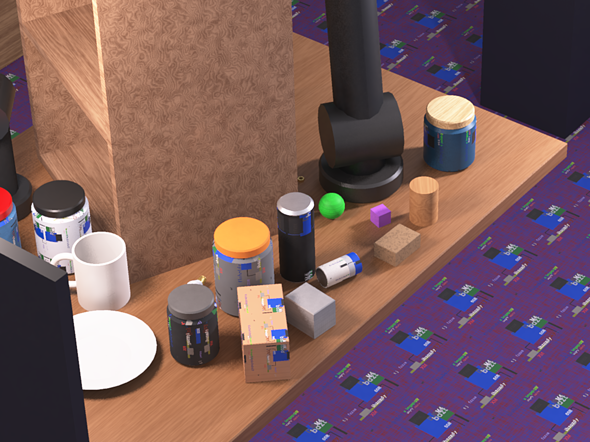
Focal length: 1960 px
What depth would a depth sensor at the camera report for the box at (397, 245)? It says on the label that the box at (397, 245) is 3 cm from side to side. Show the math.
Real span ≈ 3.0 cm (your figure)
Edge pixels: (387, 233), (406, 257)
Apparent span = √((406 − 387)² + (257 − 233)²) = 31 px
Distance = focal length × real span ÷ apparent span = 1960 × 3.0 ÷ 31 = 189.7 cm
